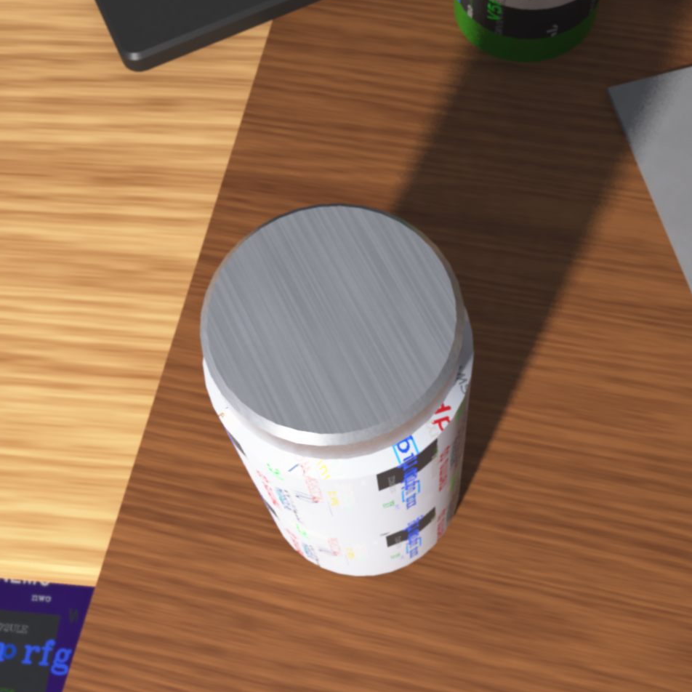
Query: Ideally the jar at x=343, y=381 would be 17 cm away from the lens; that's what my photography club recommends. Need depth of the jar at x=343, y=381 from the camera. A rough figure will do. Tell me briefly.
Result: The jar at x=343, y=381 sits 25 cm from the camera.
